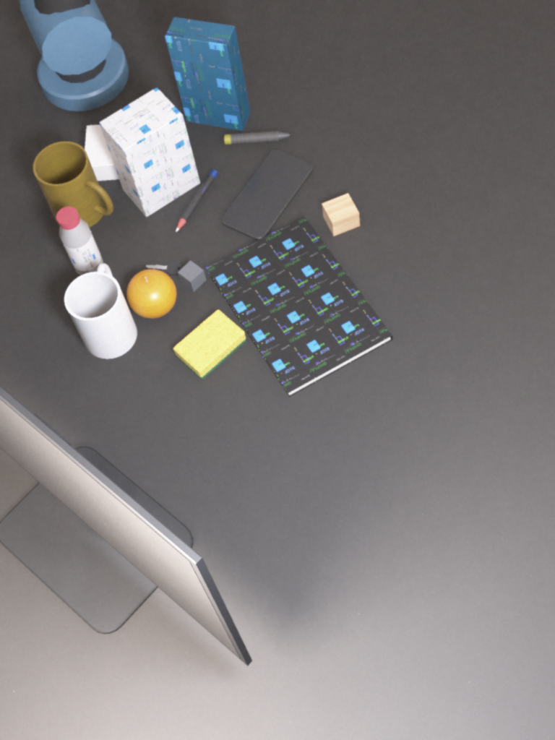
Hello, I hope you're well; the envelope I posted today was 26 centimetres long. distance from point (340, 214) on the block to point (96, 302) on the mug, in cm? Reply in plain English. 36.8 centimetres
